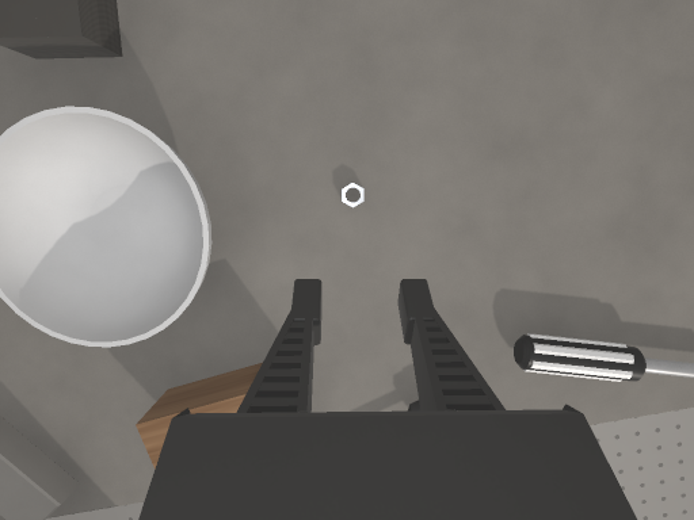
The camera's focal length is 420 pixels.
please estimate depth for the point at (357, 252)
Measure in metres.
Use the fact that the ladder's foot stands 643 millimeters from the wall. Relative to the camera, the point at (357, 252) sits at a depth of 0.262m.
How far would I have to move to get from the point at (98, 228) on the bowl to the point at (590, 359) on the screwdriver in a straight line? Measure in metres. As the crow flies, the point at (98, 228) on the bowl to the point at (590, 359) on the screwdriver is 0.308m.
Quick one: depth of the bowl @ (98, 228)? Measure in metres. Measured from the camera, the bowl @ (98, 228) is 0.259m away.
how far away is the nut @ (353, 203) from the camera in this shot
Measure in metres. The distance from the camera to the nut @ (353, 203) is 0.249m.
